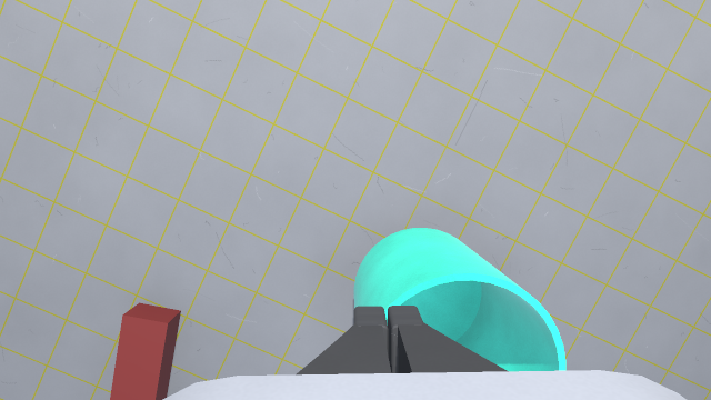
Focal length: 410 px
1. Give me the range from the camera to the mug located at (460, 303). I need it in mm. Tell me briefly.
260 mm.
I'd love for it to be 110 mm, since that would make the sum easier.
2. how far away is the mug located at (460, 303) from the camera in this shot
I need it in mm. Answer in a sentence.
Its depth is about 260 mm.
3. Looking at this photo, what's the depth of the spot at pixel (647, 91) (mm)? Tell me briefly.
Approximately 252 mm.
